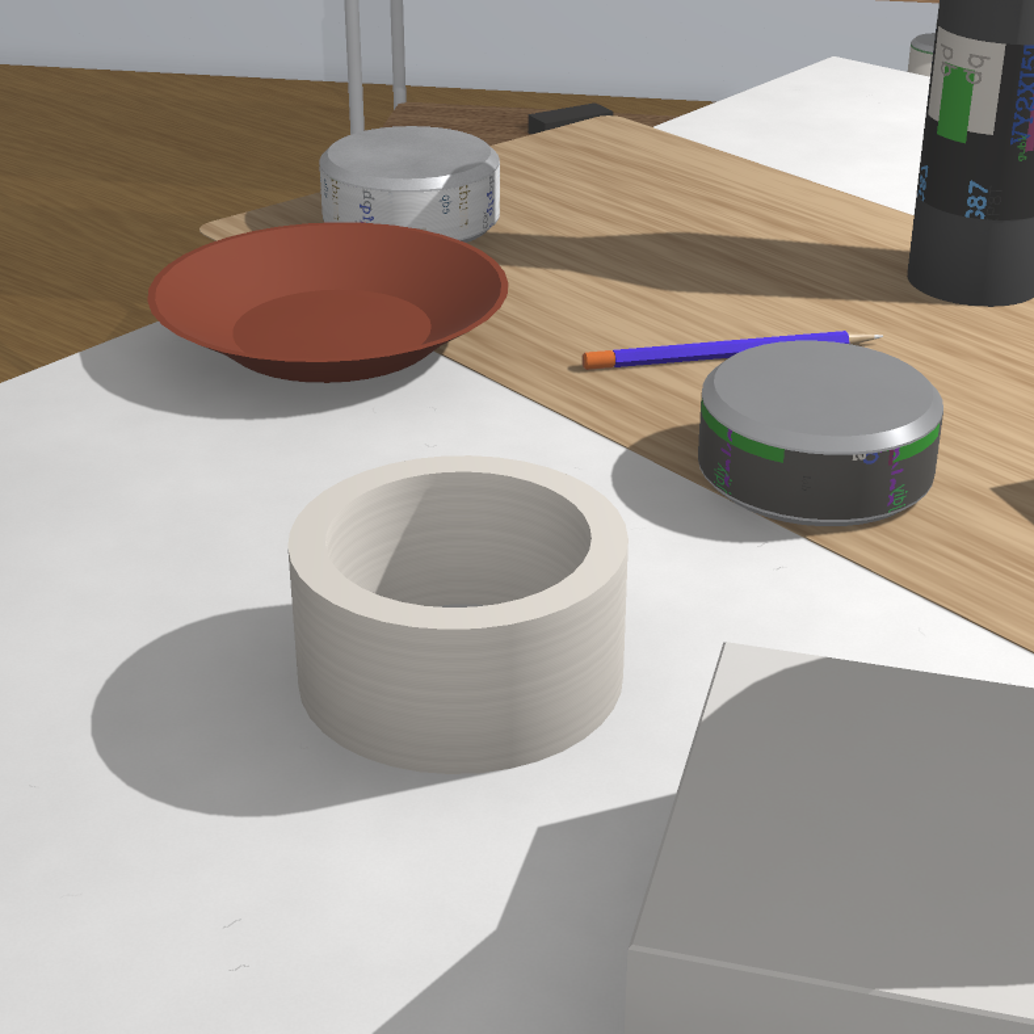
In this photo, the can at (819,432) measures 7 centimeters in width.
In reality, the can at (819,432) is 7 centimeters wide.
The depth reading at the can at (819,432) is 51 centimeters.
